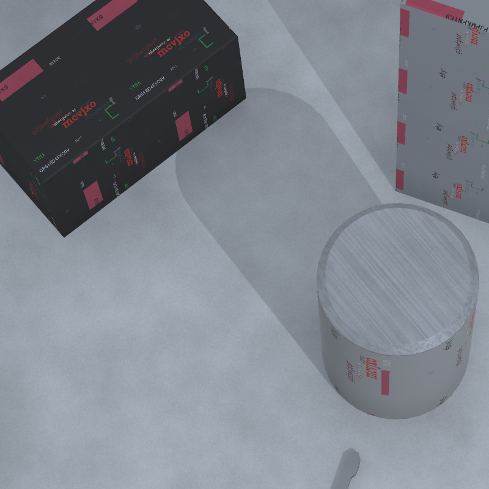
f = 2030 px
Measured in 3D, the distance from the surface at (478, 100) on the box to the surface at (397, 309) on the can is 10.2 cm.
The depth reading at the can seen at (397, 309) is 91.4 cm.
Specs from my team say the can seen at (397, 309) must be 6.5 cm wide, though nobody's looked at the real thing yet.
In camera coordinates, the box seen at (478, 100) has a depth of 91.8 cm.
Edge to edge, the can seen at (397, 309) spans 7.1 cm.
